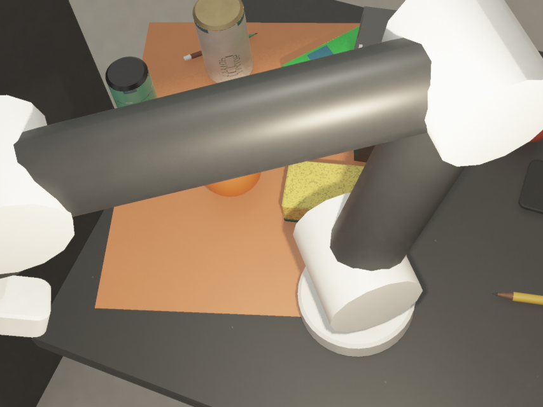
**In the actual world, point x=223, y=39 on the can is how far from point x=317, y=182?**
223 mm.

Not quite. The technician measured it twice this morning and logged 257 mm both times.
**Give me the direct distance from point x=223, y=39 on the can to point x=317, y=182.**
257 mm.

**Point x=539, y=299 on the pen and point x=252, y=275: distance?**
389 mm.

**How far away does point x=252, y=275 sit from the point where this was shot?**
1216 mm.

